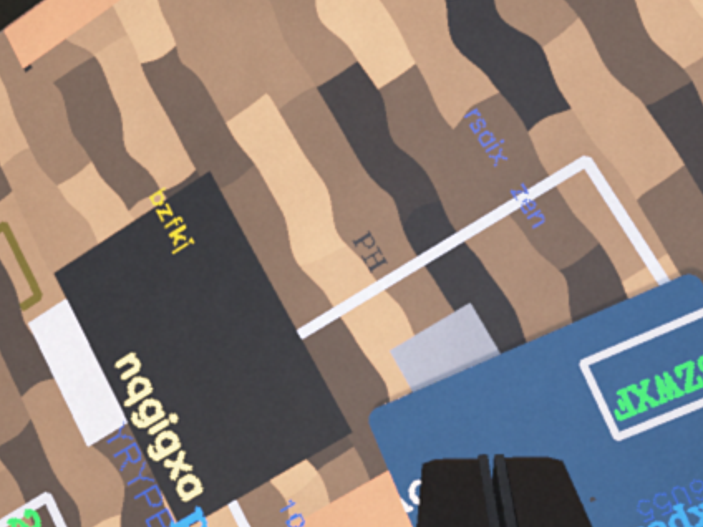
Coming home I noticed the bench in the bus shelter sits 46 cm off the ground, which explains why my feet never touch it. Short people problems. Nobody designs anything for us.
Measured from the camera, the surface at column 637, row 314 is 18 cm away.
